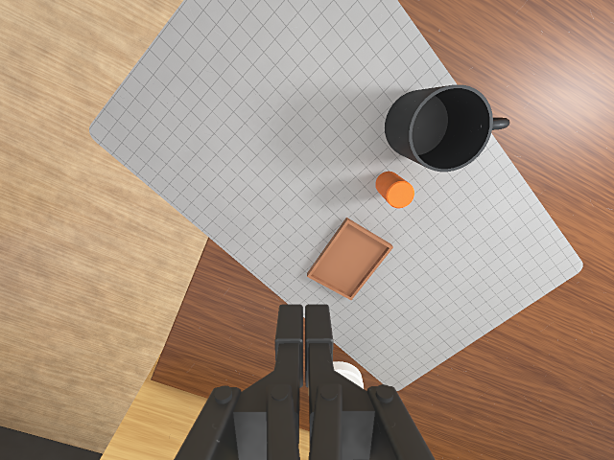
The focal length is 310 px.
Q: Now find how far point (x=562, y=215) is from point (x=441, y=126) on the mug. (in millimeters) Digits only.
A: 229
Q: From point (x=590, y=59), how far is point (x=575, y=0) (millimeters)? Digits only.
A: 70
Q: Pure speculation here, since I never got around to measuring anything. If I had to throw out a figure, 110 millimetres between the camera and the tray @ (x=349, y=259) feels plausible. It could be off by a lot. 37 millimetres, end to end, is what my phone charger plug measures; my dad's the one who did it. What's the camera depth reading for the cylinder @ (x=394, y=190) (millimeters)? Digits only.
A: 363
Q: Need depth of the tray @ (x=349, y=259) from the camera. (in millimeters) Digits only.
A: 461
